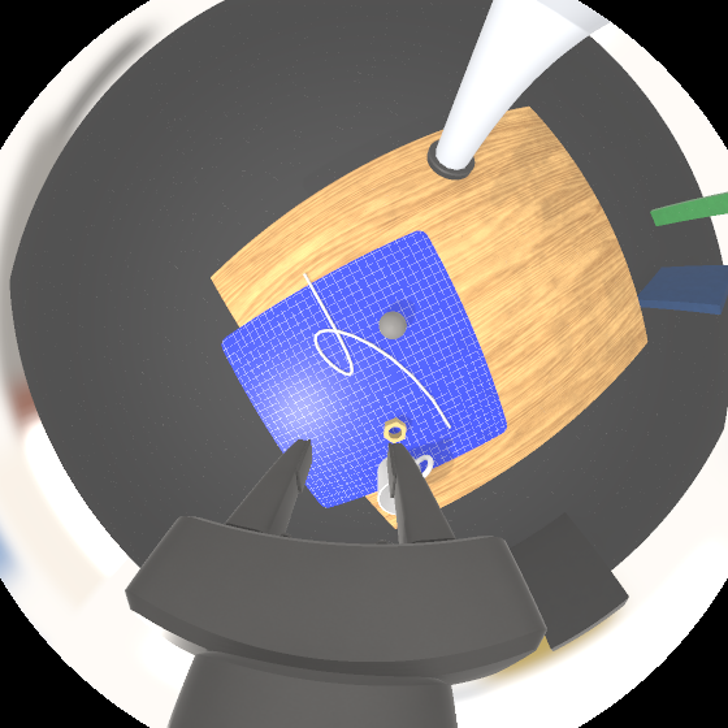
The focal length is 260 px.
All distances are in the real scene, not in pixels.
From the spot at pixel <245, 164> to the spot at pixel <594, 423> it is 260 cm.
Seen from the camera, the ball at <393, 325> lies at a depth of 40 cm.
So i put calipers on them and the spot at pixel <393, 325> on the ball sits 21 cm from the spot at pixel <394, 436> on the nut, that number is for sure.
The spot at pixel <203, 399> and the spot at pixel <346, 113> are 179 cm apart.
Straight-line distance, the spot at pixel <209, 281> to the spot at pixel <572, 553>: 283 cm.
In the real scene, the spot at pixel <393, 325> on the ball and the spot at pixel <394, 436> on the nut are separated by 21 cm, point to point.
